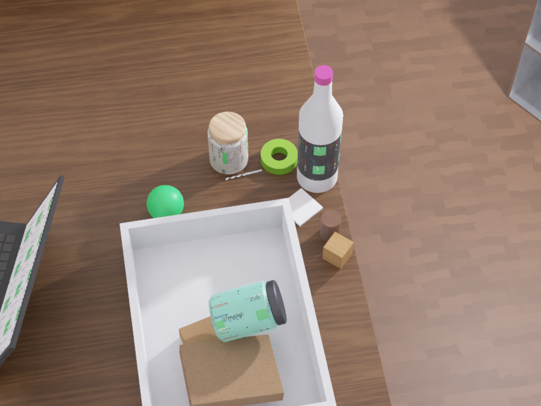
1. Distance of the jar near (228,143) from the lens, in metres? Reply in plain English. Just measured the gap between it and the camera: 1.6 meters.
That's given as 1.6 meters.
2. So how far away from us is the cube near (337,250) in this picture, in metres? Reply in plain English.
The depth is 1.6 meters.
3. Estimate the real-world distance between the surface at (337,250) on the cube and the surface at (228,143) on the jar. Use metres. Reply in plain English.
It comes to 0.2 meters.
